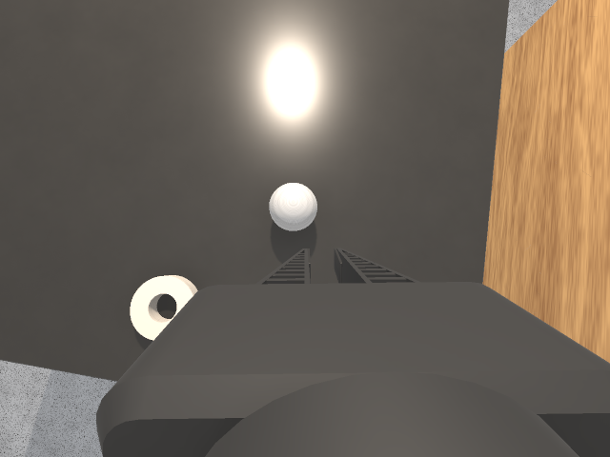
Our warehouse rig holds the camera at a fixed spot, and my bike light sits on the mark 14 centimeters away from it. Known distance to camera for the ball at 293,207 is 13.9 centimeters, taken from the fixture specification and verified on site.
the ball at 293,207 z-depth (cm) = 13.9
